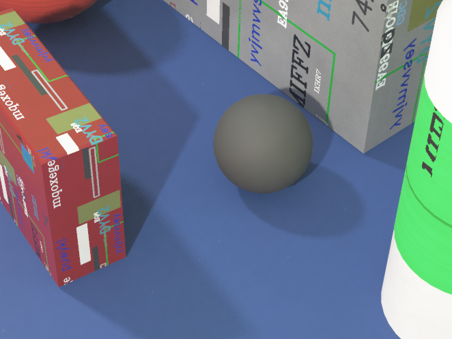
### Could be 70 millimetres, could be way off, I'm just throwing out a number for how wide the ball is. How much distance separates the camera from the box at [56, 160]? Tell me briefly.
Roughly 365 millimetres.

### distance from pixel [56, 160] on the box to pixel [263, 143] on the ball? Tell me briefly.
Roughly 92 millimetres in a straight line.

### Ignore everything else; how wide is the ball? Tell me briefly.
About 41 millimetres.

